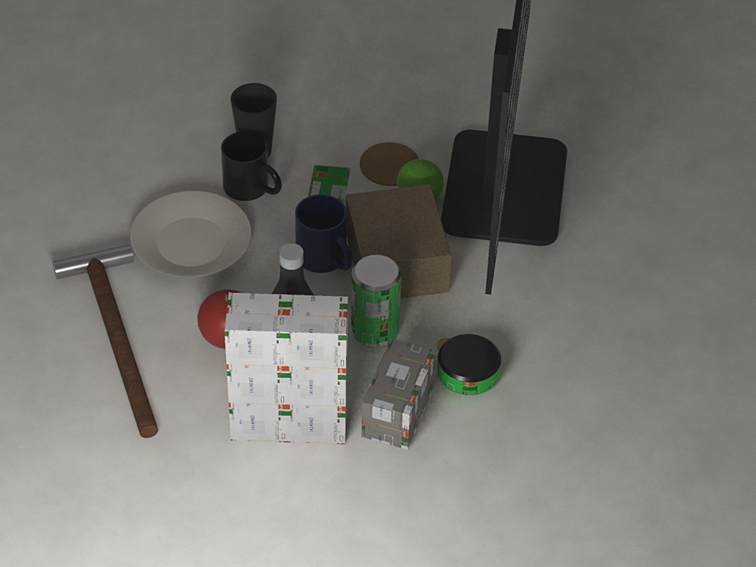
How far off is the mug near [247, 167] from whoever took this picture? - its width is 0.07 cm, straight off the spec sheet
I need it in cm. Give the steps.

0.07 cm can't be right, so I'll go by the picture.
True span ≈ 6.8 cm
Edge pixels: (222, 171), (267, 160)
Apparent span = √((267 − 222)² + (171 − 160)²) = 46 px
Focal length ≈ 2030 px
Distance from the camera = focal length × true span / apparent span = 2030 × 6.8 / 46 = 300.1 cm
